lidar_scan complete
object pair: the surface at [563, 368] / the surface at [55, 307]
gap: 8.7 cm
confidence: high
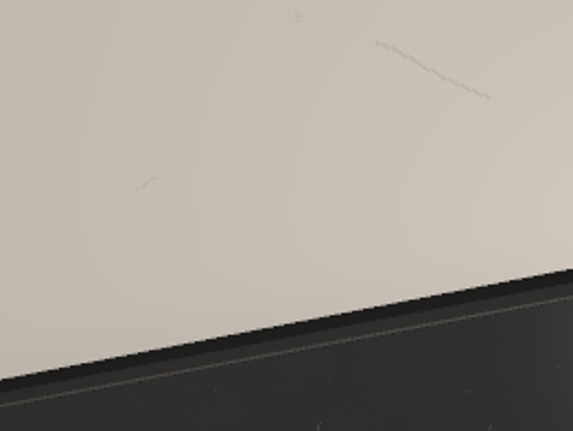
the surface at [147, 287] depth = 13.1 cm
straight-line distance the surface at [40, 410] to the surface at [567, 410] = 9 cm
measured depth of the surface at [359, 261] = 13 cm
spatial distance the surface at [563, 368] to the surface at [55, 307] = 8.7 cm
